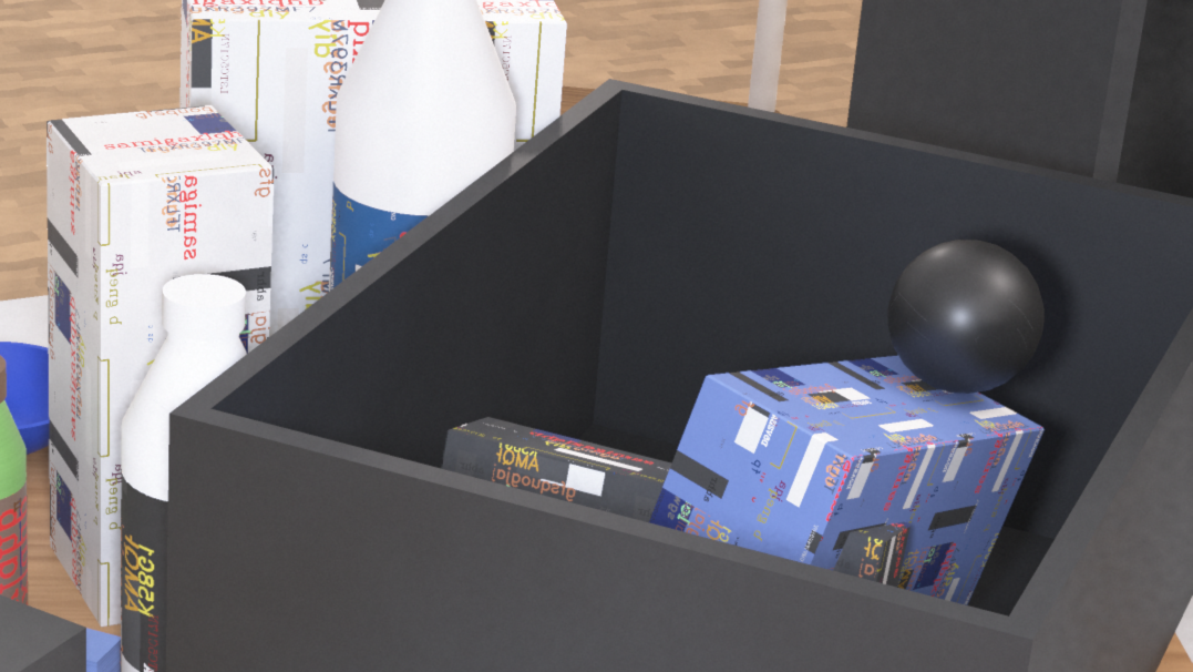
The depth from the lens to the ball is 113.2cm.
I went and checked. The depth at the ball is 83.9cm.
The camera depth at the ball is 83.9cm.
